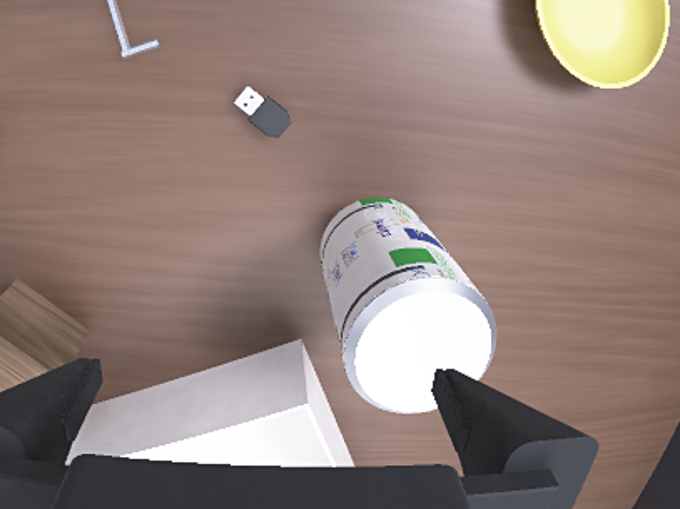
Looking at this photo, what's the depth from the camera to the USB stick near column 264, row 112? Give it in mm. 286mm
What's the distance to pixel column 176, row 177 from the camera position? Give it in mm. 301mm
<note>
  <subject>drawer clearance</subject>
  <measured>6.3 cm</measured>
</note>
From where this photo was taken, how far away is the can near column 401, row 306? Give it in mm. 209mm
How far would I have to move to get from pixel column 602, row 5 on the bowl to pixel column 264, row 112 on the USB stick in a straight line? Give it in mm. 217mm
